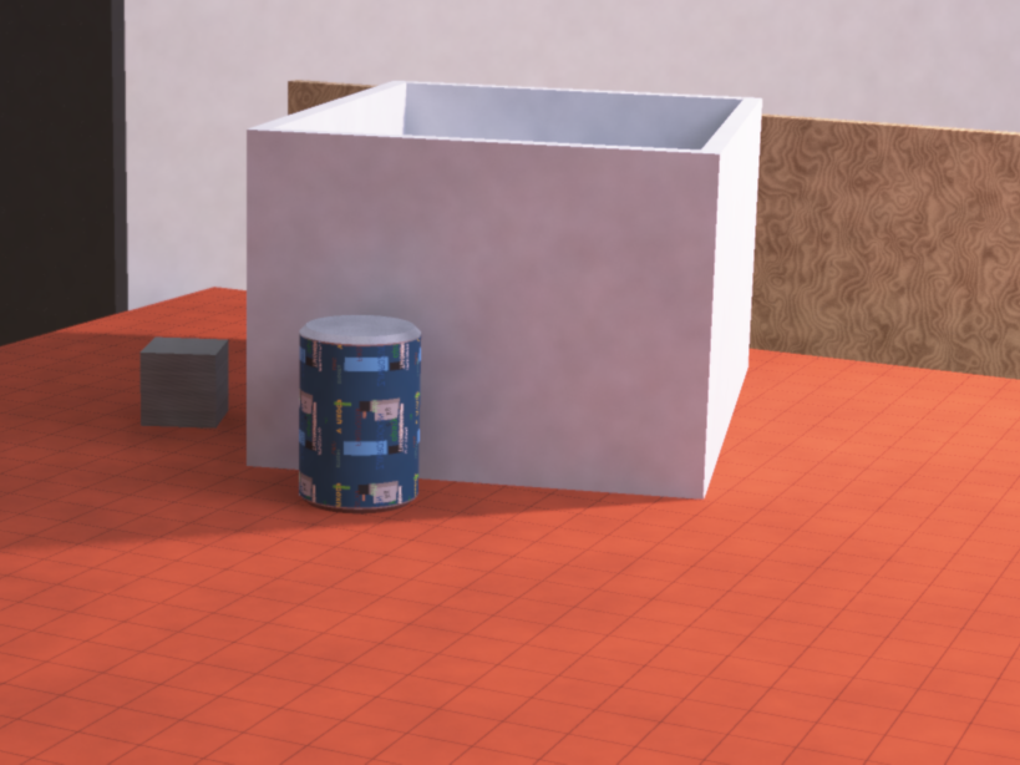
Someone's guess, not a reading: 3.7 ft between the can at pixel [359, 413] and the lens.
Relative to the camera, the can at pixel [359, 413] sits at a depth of 4.1 ft.
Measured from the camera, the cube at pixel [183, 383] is 4.8 ft away.
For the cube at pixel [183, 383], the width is 0.2 ft.
